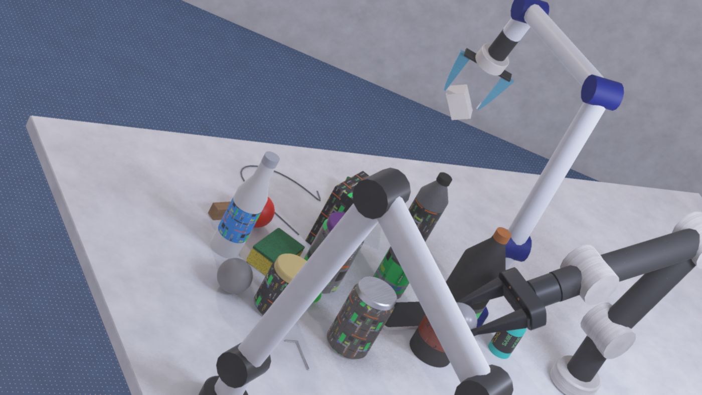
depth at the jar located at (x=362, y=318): 3.48 metres.
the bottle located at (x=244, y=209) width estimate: 0.06 metres.
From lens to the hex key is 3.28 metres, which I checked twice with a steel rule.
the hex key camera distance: 3.28 metres.
